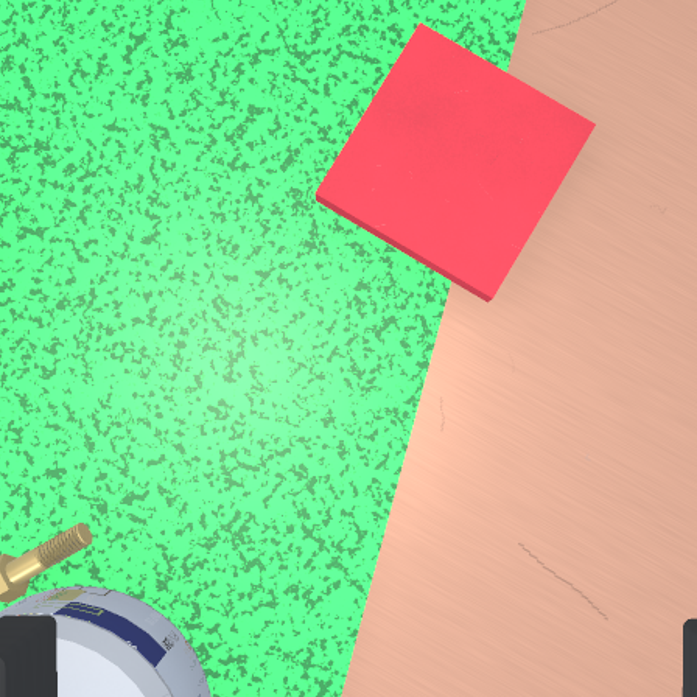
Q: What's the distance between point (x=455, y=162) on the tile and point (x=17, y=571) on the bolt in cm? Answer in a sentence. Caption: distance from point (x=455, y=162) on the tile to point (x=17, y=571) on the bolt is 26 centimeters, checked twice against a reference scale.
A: A straight line from point (x=455, y=162) on the tile to point (x=17, y=571) on the bolt would be 26 centimeters long.
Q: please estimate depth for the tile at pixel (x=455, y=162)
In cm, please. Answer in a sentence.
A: The depth of the tile at pixel (x=455, y=162) is 27.6 centimeters.
